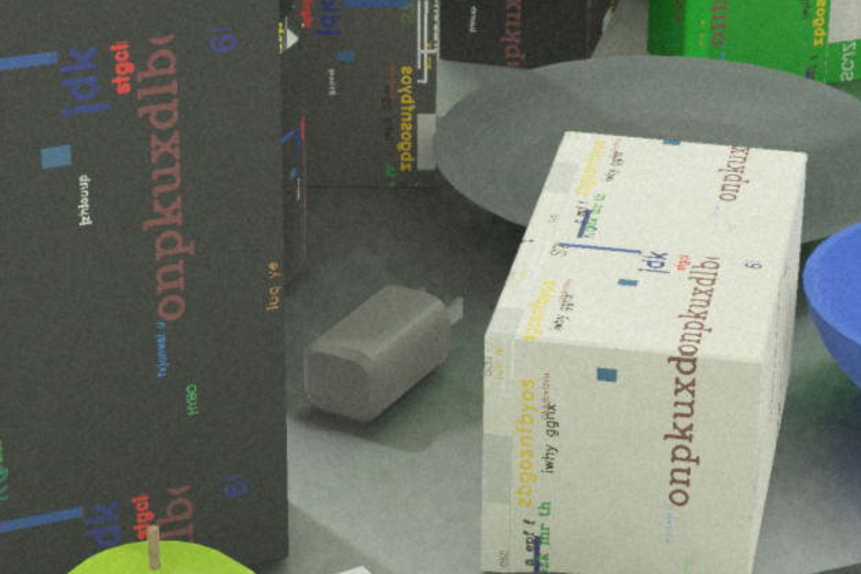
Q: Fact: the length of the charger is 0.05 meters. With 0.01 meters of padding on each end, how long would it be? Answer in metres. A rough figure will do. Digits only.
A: 0.07
